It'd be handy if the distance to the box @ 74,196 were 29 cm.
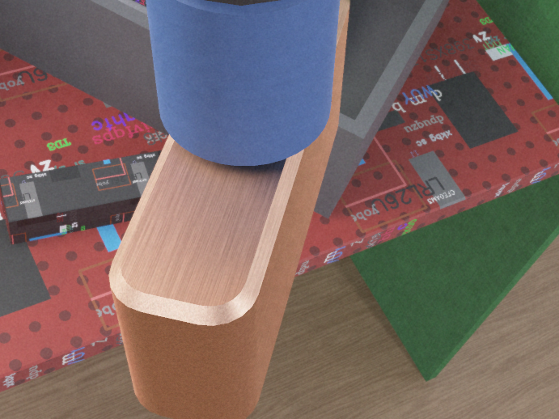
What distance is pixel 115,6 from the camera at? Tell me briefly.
The range from the camera to pixel 115,6 is 74 cm.
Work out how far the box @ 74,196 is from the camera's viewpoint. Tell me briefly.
The camera is separated from the box @ 74,196 by 74 cm.
